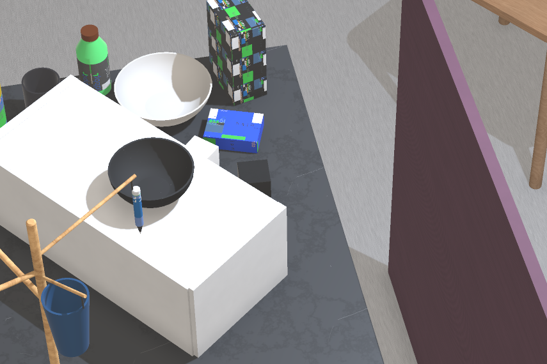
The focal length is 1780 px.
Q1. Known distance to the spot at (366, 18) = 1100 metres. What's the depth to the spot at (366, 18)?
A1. Roughly 4.31 metres. The 1100 metres figure must have the wrong number or unit.

